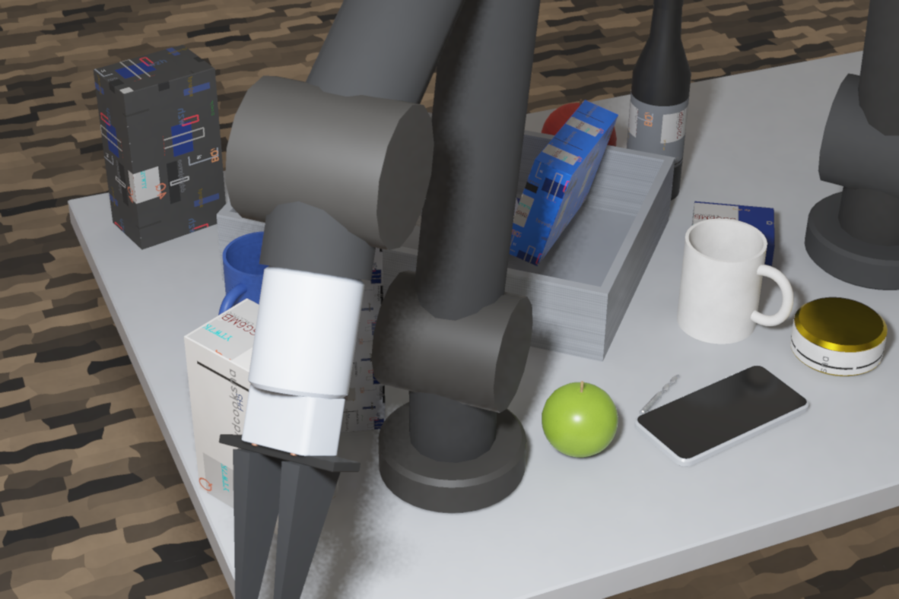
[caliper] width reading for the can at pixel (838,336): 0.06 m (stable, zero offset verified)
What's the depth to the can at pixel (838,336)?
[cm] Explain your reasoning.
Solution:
Real size = 6.0 cm, as given
Opposite edges: (792, 329), (885, 344)
Apparent size = √((885 - 792)² + (344 - 329)²) = 94 px
Focal length ≈ 1640 px
Distance = focal length × real size / apparent size = 1640 × 6.0 / 94 = 104.7 cm
